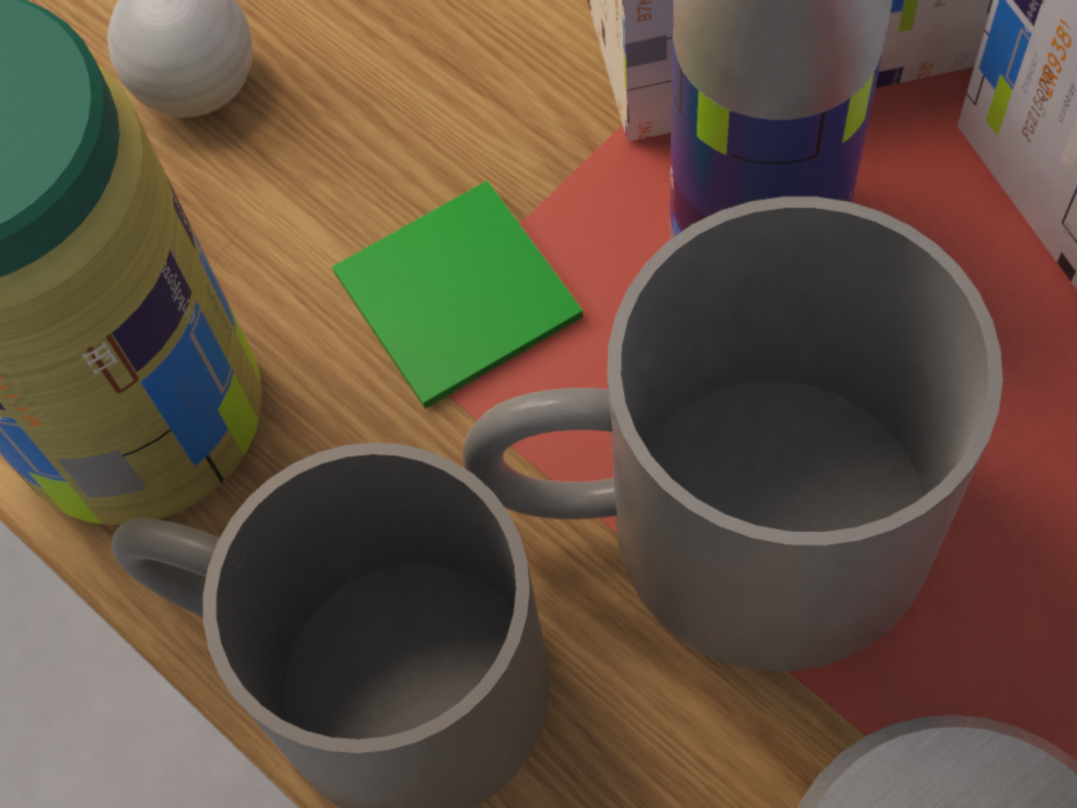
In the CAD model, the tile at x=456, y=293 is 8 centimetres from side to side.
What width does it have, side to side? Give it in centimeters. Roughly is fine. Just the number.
8
